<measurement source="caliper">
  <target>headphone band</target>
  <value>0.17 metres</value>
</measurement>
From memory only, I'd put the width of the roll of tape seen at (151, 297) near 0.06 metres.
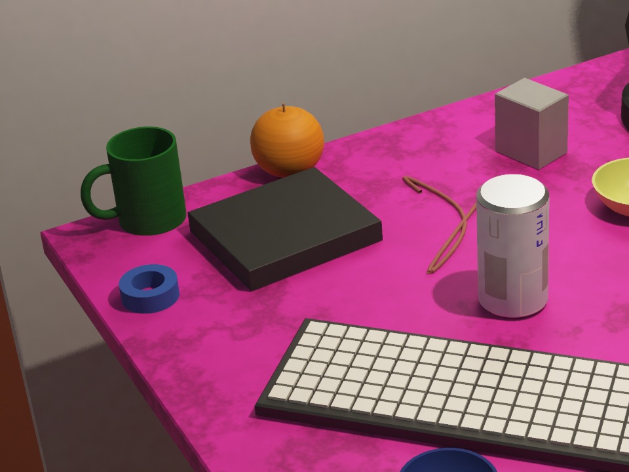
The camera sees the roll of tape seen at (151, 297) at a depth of 1.43 metres.
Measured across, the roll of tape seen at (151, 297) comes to 0.05 metres.
